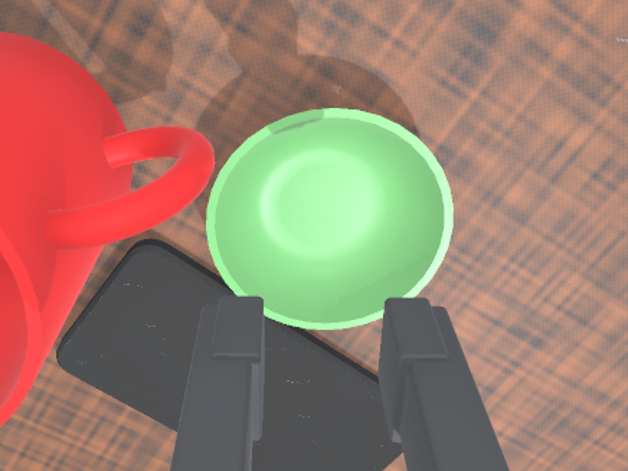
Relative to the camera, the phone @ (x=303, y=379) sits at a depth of 25.7 cm.
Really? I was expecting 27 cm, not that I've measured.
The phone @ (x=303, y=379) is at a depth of 25.7 cm.
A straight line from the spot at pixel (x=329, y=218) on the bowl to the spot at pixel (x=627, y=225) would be 11.5 cm long.
